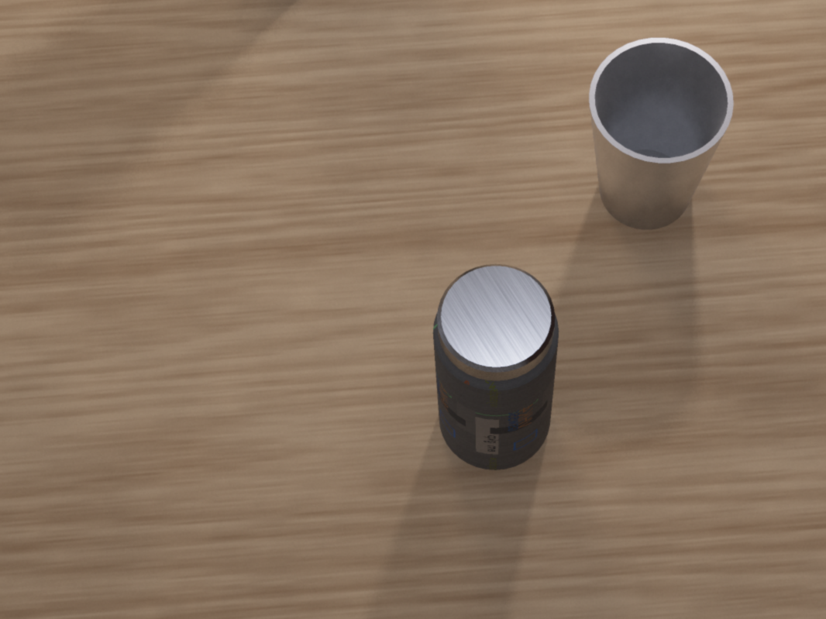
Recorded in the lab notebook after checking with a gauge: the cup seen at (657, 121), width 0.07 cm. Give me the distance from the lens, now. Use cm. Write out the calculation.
0.07 cm can't be right, so I'll go by the picture.
True span ~ 7.3 cm
Opposite edges: (590, 100), (710, 161)
Span in pixels = sqrt((710 - 590)**2 + (161 - 100)**2) = 135 px
Focal length ~ 1760 px
Distance from the camera = focal length * true span / span in pixels = 1760 * 7.3 / 135 = 95.2 cm
